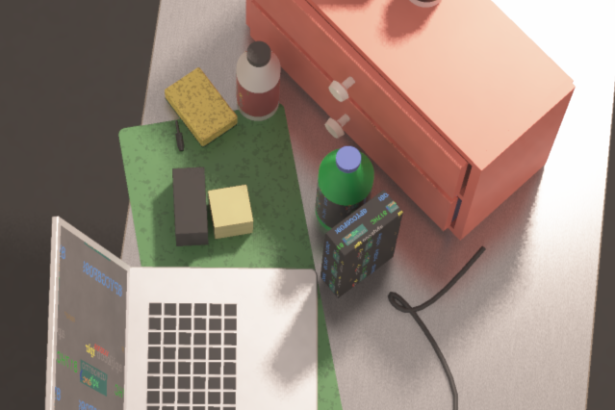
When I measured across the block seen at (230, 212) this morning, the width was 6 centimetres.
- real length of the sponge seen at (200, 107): 11 centimetres.
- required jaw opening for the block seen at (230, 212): 6 centimetres.
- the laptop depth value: 359 centimetres.
